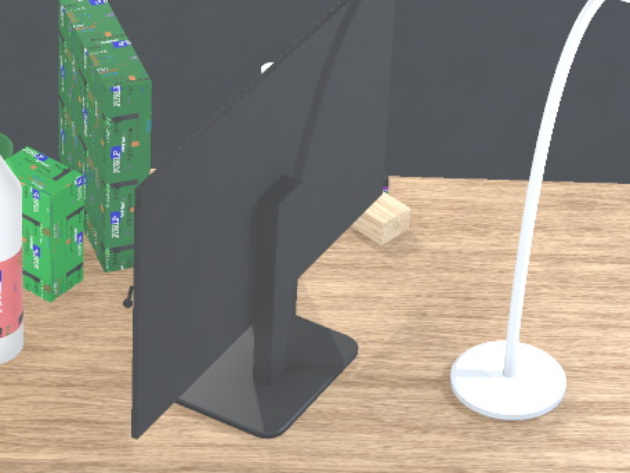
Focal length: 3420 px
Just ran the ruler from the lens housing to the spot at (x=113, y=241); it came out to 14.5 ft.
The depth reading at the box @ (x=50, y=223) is 14.2 ft.
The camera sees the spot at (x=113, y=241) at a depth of 14.5 ft.
